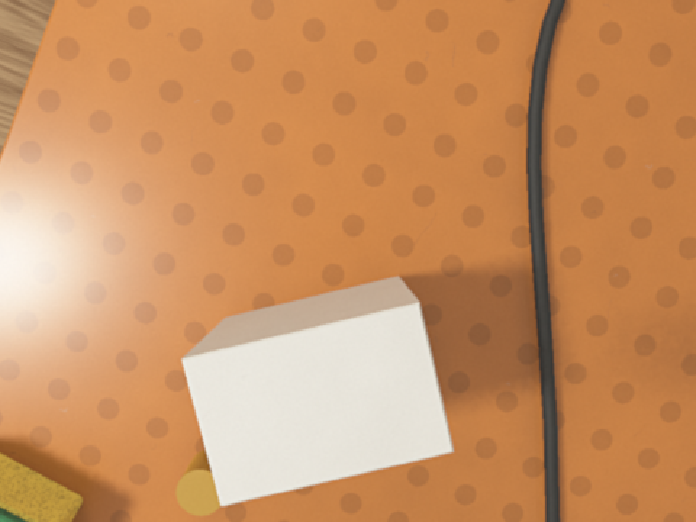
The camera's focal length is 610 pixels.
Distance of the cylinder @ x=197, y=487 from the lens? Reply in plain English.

The cylinder @ x=197, y=487 sits 276mm from the camera.

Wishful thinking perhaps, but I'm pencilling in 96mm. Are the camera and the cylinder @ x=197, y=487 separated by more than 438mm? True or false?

false

